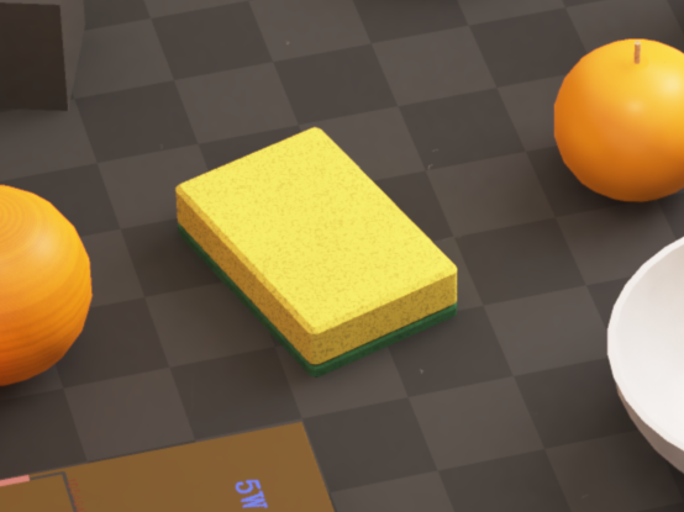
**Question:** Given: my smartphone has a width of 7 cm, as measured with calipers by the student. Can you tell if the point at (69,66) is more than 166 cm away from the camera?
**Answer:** yes

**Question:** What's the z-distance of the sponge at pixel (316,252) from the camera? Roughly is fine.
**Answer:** ~203 cm

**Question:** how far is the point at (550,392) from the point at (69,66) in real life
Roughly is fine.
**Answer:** ~27 cm

